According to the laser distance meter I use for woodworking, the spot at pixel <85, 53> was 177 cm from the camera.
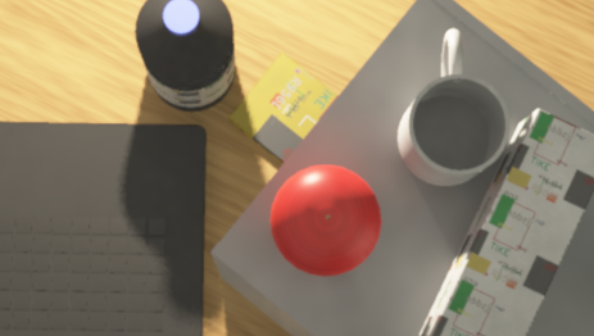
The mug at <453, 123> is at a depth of 125 cm.
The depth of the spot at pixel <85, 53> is 177 cm.
